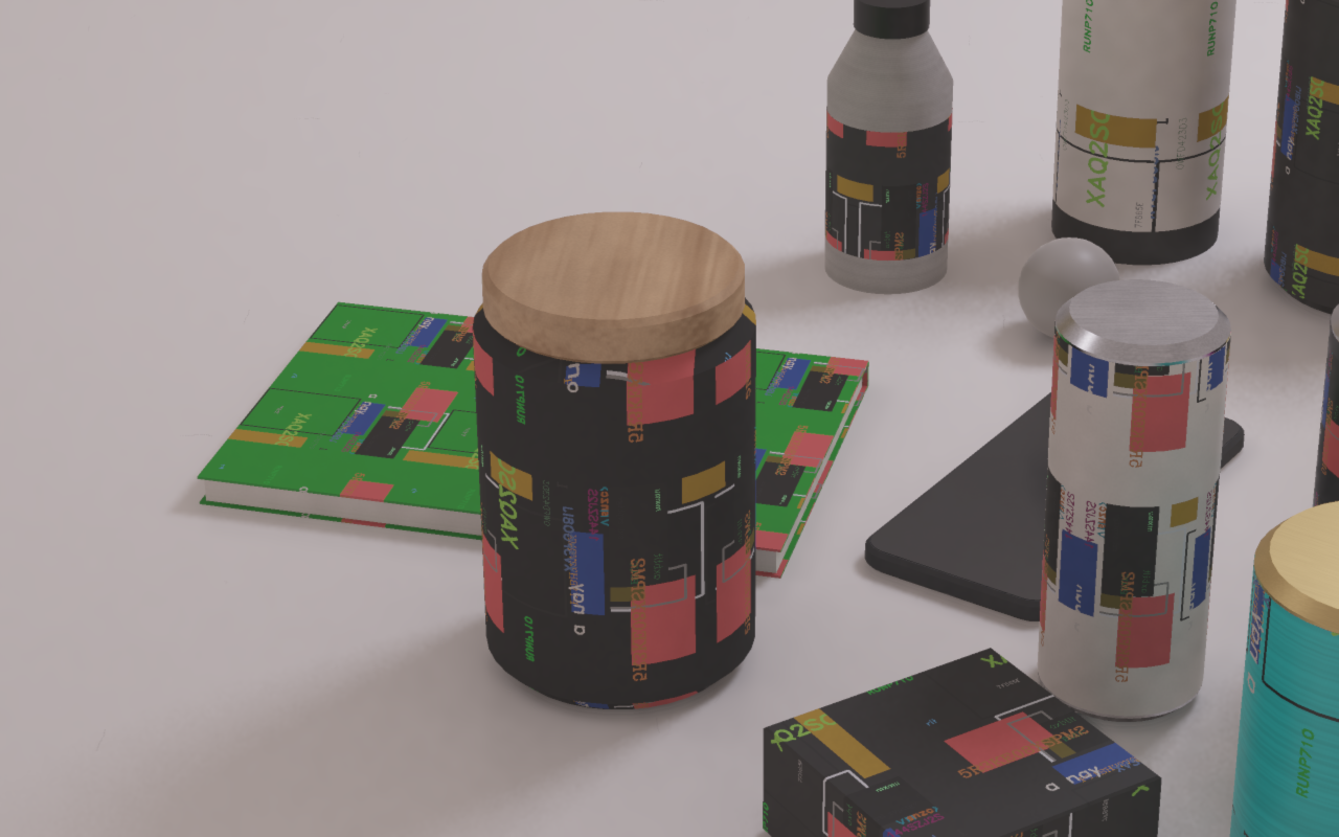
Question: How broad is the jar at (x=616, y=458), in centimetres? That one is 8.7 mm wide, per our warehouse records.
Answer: About 8.7 centimeters, going by the photo. Is 8.7 mm a typo?

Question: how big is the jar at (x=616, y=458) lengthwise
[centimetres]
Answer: approx. 15.8 centimeters

